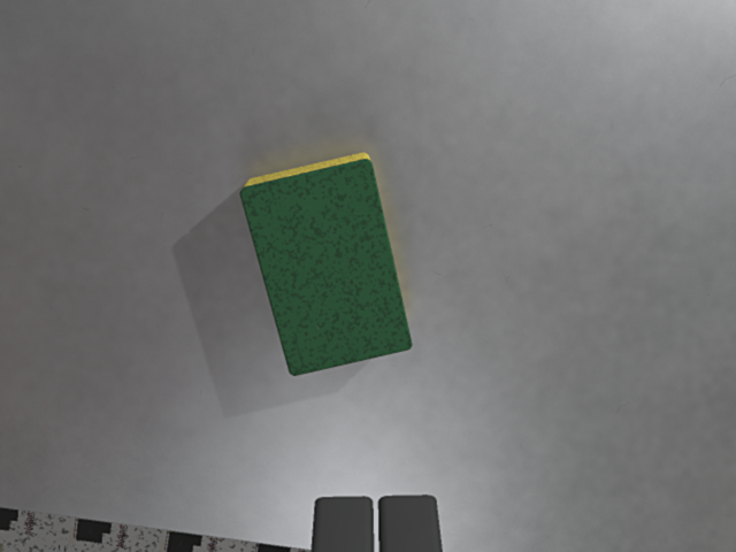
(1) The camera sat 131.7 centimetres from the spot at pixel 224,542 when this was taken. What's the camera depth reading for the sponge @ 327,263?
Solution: 36.3 centimetres
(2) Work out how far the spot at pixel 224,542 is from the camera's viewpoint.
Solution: 131.7 centimetres
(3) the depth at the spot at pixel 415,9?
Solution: 36.4 centimetres
